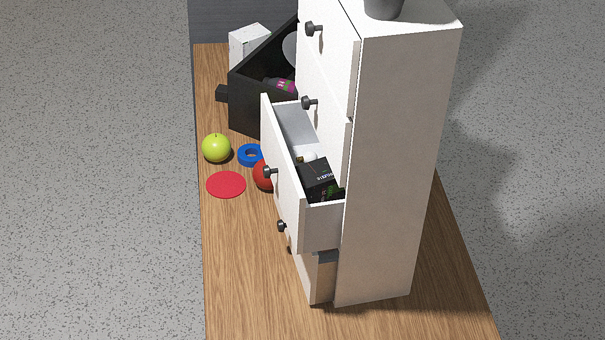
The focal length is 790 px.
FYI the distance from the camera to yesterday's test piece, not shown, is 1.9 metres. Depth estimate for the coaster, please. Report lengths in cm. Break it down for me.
Real span ≈ 9.4 cm
Edges: (205, 184), (246, 184)
Span in the image = 246 - 205 = 41 px
Distance = focal length × real span / span in the image = 790 × 9.4 / 41 = 181.1 cm
